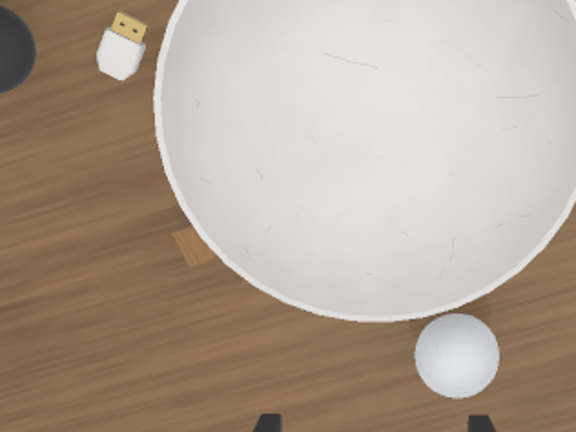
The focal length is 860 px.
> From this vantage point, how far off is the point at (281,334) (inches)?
18.1 inches
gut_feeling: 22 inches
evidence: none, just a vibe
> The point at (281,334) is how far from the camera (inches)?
18.1 inches
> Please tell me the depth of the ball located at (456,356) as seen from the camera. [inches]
16.1 inches
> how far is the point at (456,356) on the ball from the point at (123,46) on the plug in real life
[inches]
8.3 inches
